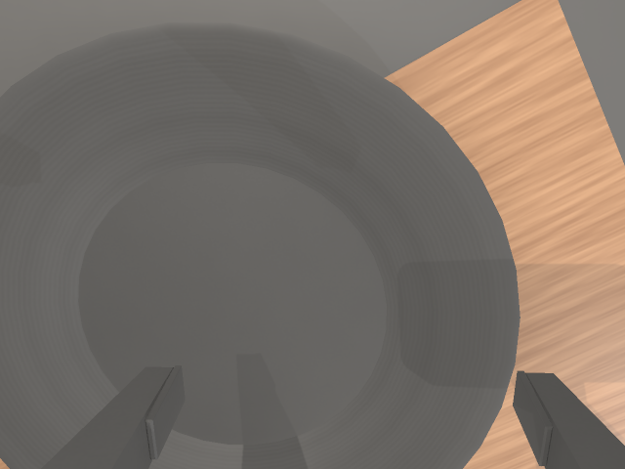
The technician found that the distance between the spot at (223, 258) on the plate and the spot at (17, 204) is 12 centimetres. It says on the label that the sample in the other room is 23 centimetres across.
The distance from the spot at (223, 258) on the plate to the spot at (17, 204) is 12 centimetres.
